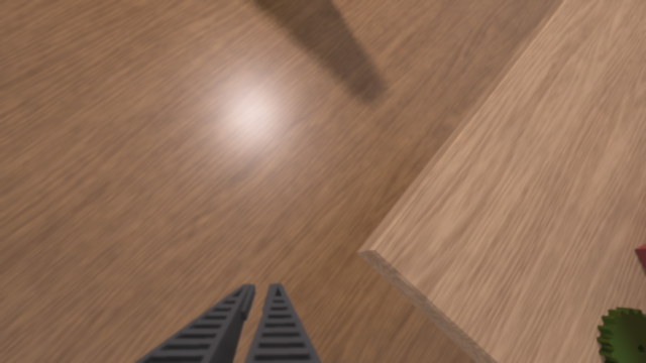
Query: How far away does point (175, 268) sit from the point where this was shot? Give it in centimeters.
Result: 92.8 centimeters.
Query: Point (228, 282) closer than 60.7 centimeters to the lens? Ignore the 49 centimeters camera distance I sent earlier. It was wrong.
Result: No.
